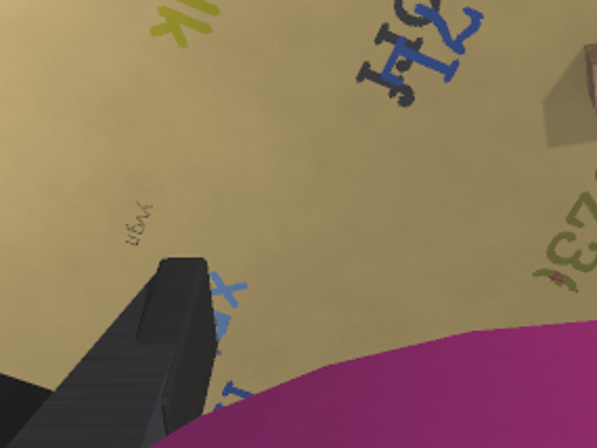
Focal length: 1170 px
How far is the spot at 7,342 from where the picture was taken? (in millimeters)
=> roughly 517 millimetres
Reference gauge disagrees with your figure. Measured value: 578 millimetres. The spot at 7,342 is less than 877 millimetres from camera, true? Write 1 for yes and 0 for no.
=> 1
